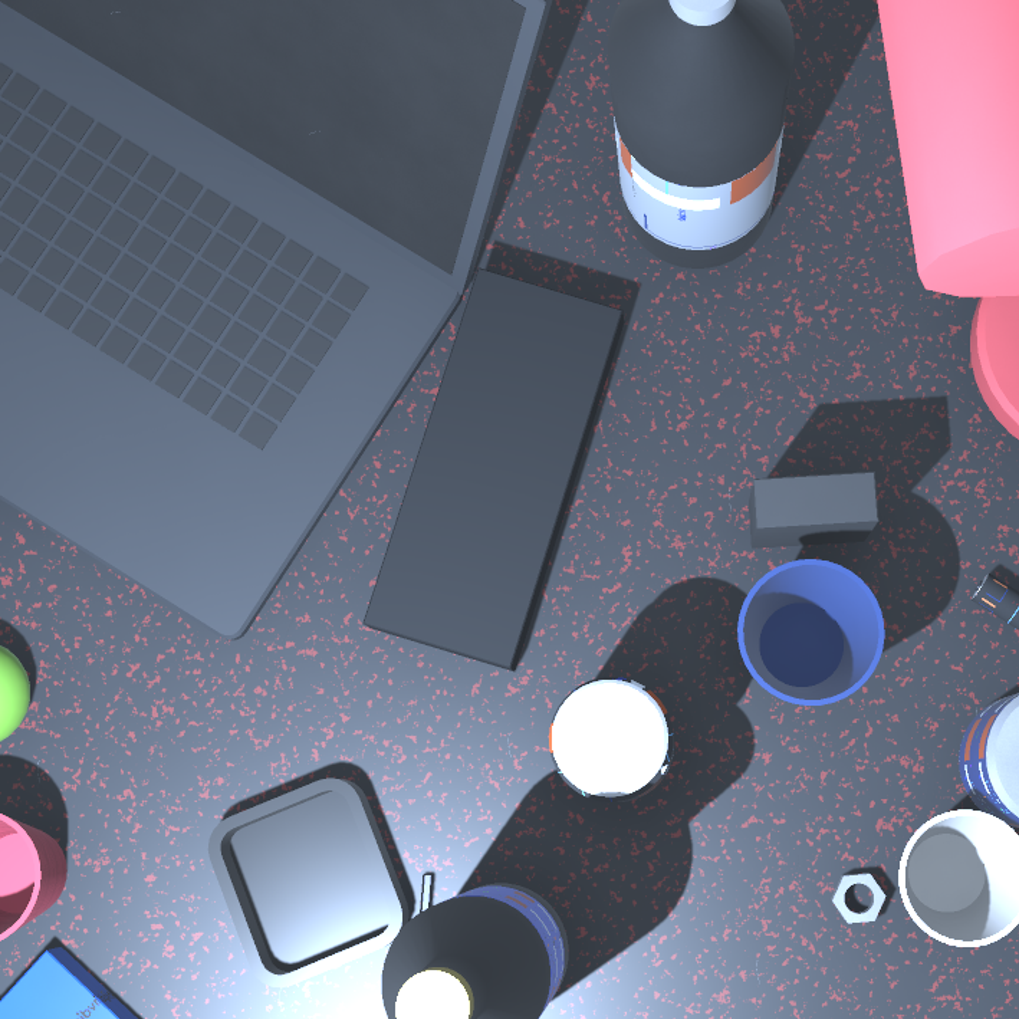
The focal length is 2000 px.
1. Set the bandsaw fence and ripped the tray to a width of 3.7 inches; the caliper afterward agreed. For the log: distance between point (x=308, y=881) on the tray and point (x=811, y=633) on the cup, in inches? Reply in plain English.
It comes to 12.8 inches.
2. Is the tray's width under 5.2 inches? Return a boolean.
True
